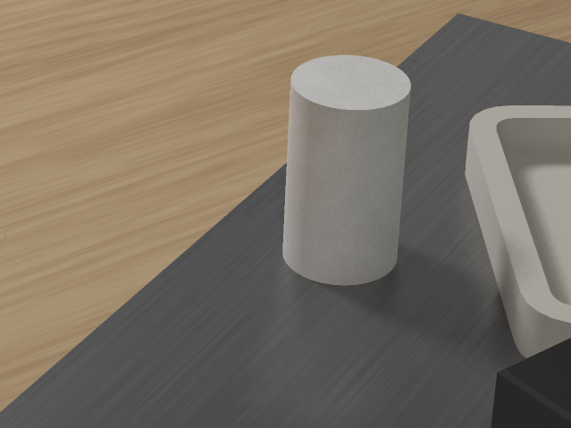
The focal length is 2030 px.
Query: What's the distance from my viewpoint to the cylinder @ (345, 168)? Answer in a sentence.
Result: That's 495 mm.
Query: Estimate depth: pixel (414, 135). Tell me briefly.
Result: Roughly 583 mm.
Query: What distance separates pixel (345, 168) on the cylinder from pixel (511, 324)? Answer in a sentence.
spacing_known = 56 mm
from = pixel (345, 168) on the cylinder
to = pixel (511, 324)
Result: I get 56 mm.
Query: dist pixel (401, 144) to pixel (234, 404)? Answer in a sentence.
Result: I get 80 mm.
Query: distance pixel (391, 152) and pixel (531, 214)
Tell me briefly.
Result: 60 mm
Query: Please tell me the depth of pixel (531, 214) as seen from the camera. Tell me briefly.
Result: 540 mm from the camera.
